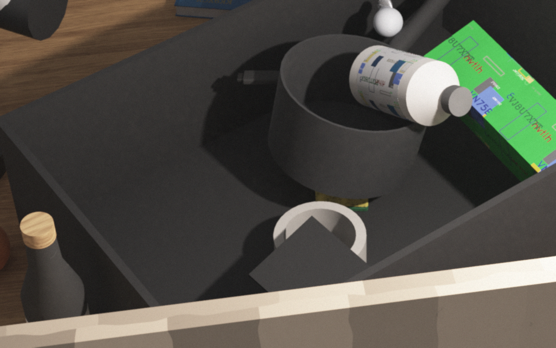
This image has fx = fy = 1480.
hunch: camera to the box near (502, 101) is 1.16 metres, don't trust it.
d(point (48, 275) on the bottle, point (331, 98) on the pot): 0.47 metres
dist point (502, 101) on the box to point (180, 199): 0.38 metres
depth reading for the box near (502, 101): 1.53 metres
